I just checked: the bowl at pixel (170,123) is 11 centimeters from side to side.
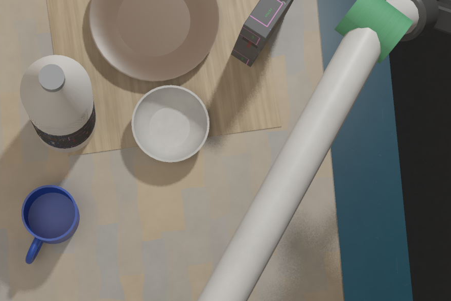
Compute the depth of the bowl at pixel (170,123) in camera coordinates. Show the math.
Actual span ~ 11.0 cm (from the question)
Endpoints: (135, 140), (204, 106)
Span in the image = sqrt((204 - 135)**2 + (140 - 106)**2) = 77 px
Focal length ~ 1090 px
Distance from the camera = focal length * actual span / span in the image = 1090 * 11.0 / 77 = 155.7 cm
